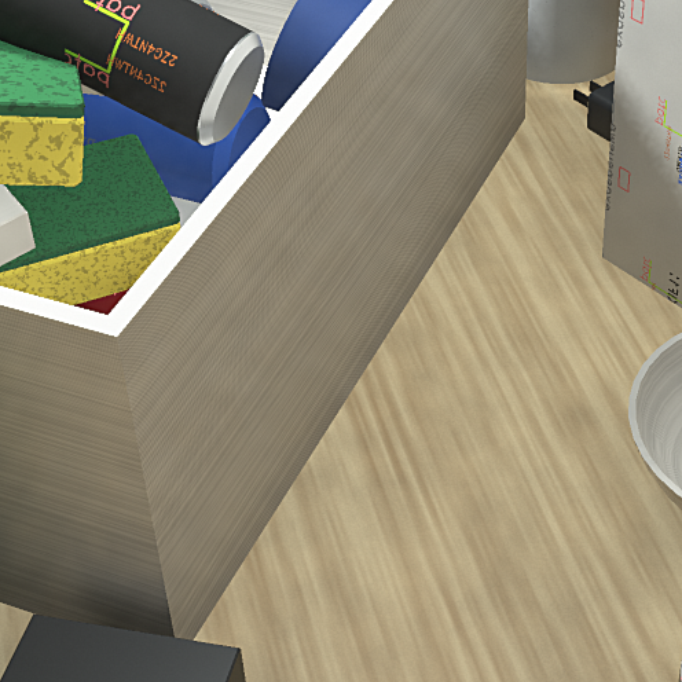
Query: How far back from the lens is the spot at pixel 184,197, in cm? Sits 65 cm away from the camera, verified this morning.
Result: 65 cm.
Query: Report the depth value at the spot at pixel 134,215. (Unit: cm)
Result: ~55.7 cm.
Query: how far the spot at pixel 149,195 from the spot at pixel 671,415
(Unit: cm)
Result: ~19.4 cm.
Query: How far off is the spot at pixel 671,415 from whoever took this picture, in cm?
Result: ~54.4 cm.
